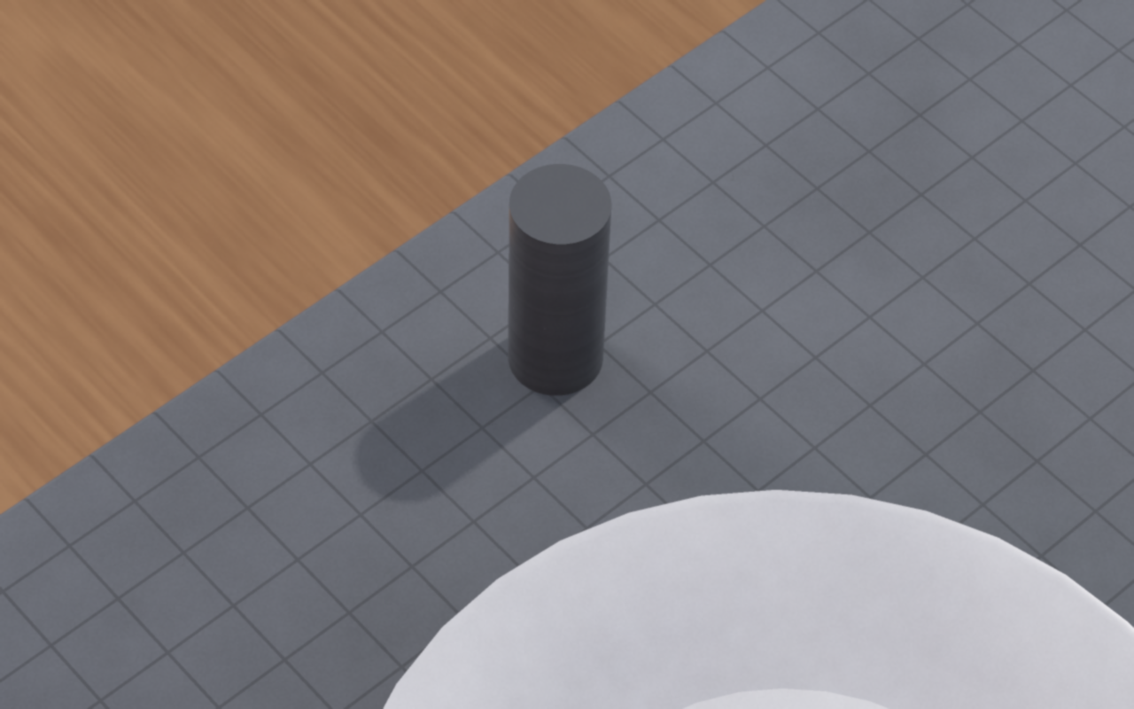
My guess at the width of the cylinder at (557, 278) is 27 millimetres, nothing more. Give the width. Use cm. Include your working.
Depth ≈ 70.1 cm
Opposite edges: (509, 278), (607, 281)
Apparent size = √((607 − 509)² + (281 − 278)²) = 98 px
Focal length ≈ 2900 px
Actual size = depth × apparent size ÷ focal length = 70.1 × 98 ÷ 2900 = 2.4 cm
